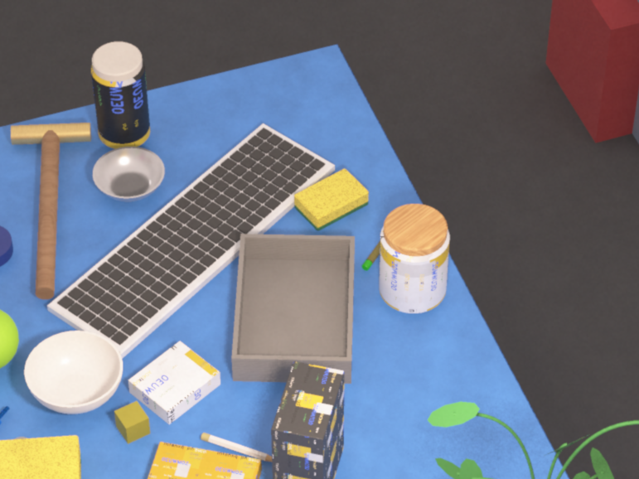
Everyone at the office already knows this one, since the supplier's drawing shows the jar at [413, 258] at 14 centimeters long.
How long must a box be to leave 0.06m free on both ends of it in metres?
Going by the figure you gave, it's 0.26m.
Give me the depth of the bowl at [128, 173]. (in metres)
The camera depth at the bowl at [128, 173] is 2.85m.
